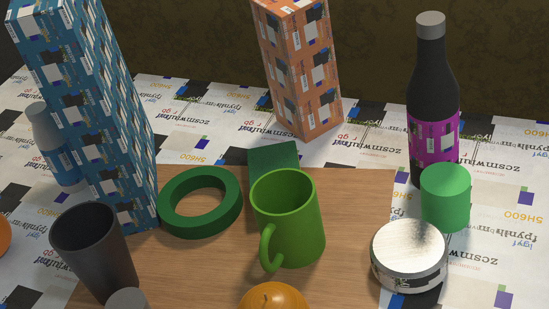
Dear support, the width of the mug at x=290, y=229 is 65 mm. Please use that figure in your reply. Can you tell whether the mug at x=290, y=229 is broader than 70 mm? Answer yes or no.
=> no
